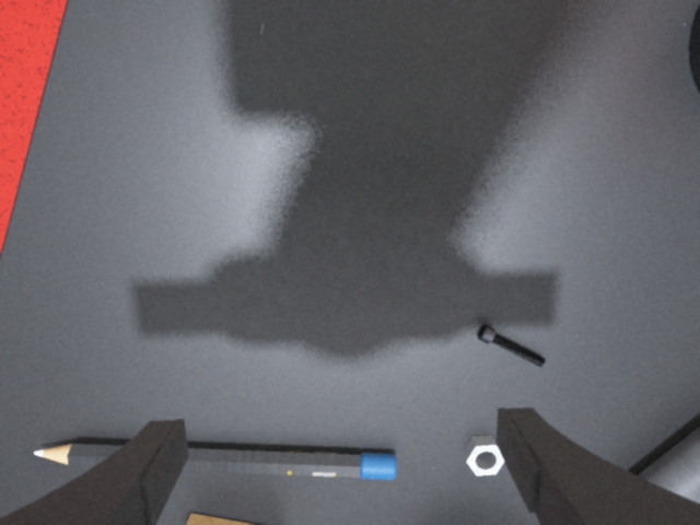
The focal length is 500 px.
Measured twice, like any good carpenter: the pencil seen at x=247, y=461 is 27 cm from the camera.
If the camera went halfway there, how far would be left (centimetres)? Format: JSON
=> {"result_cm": 13.5}
